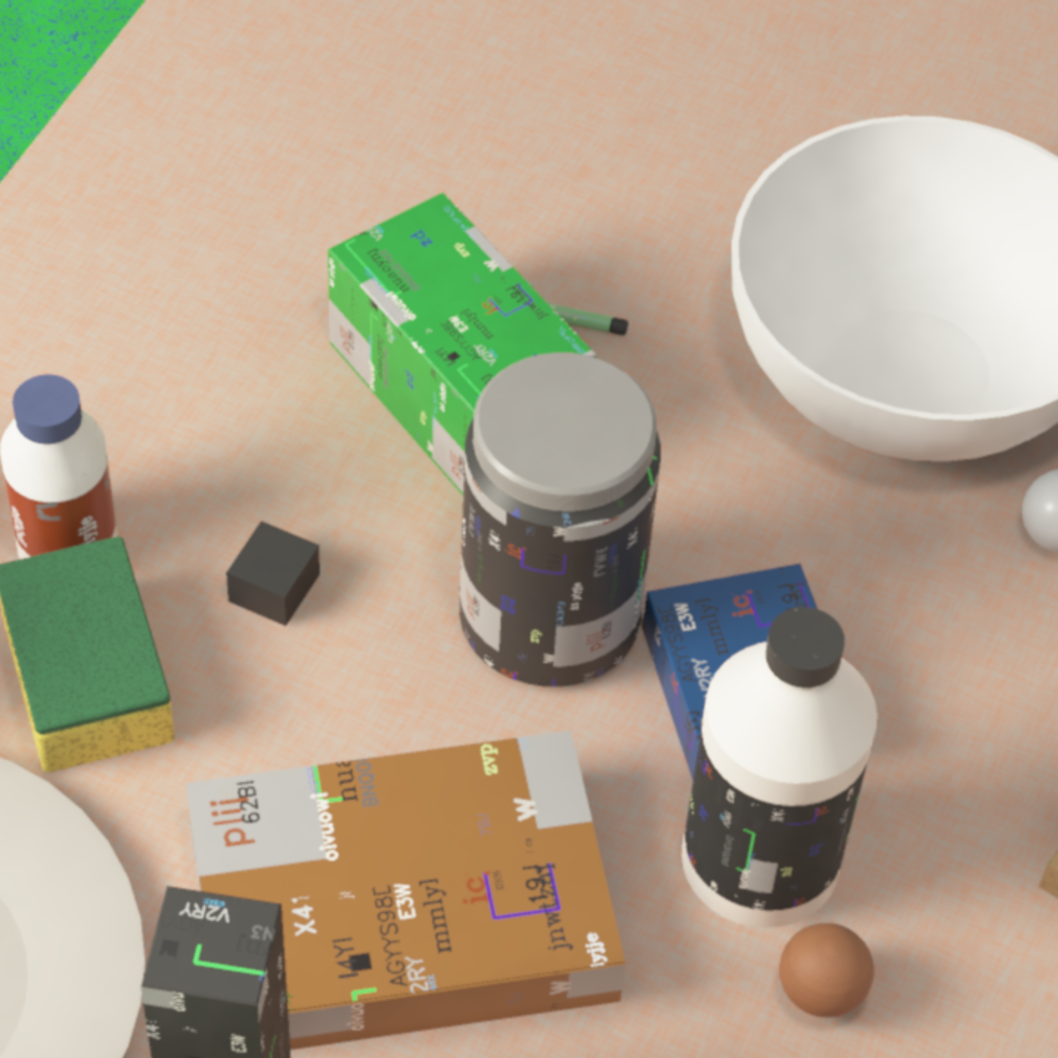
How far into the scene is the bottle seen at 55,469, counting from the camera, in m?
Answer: 1.28 meters
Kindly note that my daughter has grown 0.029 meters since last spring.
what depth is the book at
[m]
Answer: 1.21 meters
